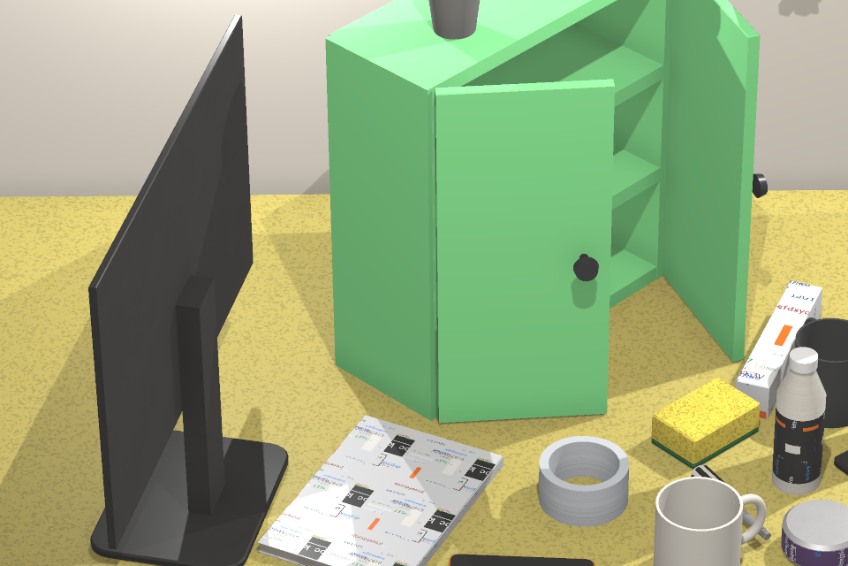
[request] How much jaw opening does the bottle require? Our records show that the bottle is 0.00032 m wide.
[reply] That 0.00032 m doesn't fit this picture. I'd estimate 0.05 m.
